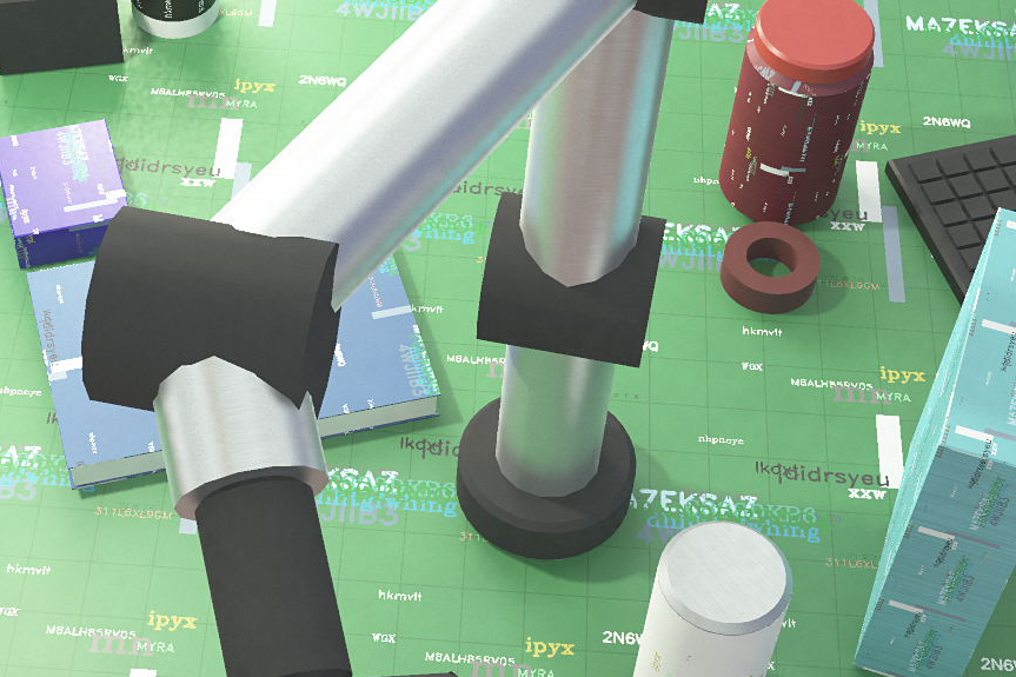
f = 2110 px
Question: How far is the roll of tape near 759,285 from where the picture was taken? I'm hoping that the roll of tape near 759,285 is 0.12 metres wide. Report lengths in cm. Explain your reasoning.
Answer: True span: about 5.7 cm
Edge pixels: (723, 254), (814, 280)
Span in pixels = sqrt((814 - 723)^2 + (280 - 254)^2) = 95 px
Depth = focal length * true span / span in pixels = 2110 * 5.7 / 95 = 126.6 cm
